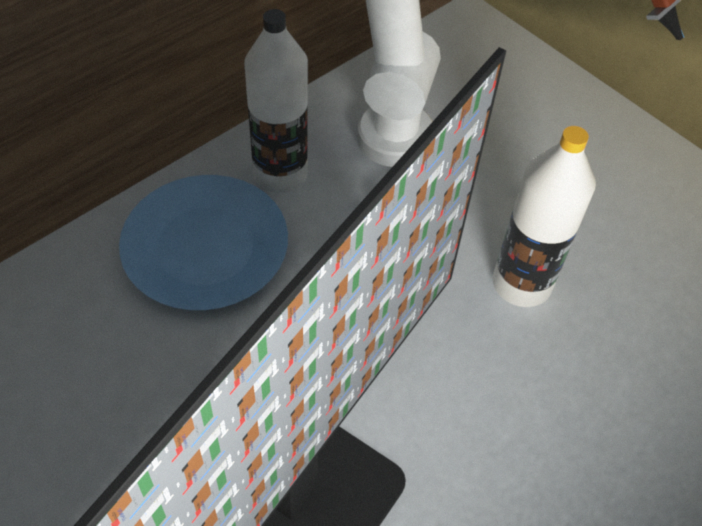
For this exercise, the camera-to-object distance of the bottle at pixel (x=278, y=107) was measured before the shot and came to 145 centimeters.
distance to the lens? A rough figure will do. 145 centimeters.
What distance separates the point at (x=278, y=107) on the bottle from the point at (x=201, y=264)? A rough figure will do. 31 centimeters.
